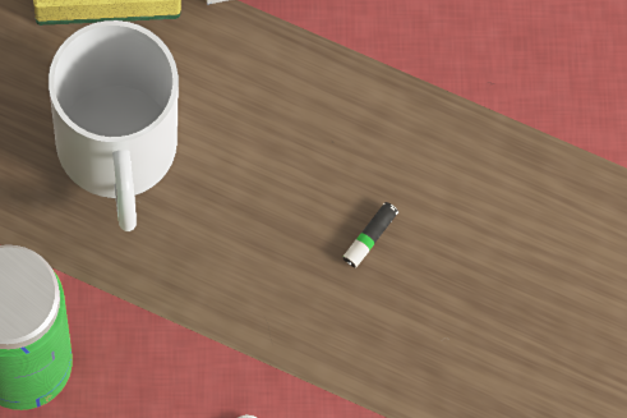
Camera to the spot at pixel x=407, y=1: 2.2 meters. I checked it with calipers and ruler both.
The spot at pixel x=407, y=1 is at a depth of 2.2 meters.
